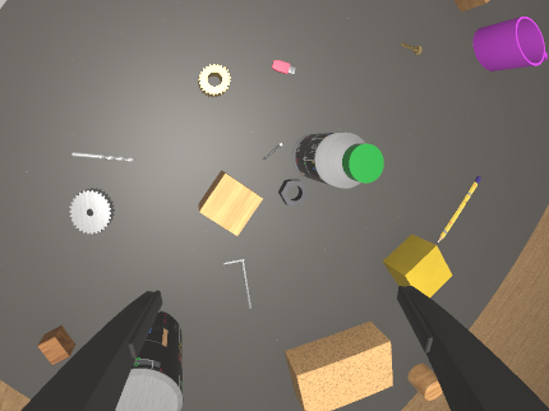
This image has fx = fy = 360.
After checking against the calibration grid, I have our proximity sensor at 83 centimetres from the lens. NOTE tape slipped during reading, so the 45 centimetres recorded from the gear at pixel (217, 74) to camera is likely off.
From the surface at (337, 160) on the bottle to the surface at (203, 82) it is 14.8 centimetres.
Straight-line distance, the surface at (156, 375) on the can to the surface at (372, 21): 42.6 centimetres.
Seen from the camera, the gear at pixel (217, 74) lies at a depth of 33.3 centimetres.
